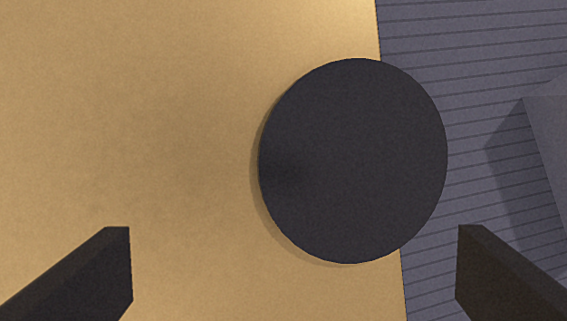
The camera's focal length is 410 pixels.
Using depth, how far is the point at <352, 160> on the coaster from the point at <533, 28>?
5.3 inches.
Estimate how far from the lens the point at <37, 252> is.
6.7 inches.
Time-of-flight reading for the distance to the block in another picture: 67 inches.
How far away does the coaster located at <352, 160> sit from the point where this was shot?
7.7 inches.
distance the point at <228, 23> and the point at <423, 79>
4 inches.
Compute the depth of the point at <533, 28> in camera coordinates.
8.6 inches.
